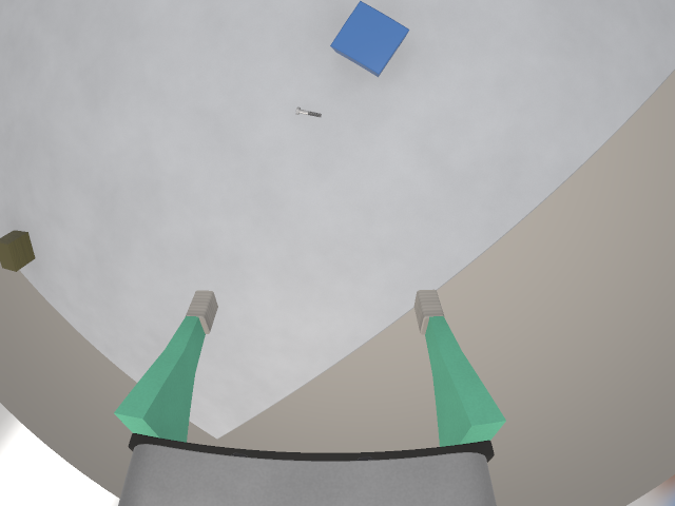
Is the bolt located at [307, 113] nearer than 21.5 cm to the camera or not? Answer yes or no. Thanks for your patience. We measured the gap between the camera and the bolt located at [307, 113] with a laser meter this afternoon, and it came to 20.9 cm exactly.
yes

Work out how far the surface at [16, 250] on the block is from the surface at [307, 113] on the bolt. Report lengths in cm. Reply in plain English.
33.8 cm

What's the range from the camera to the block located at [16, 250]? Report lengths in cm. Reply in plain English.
It's 26.3 cm away.

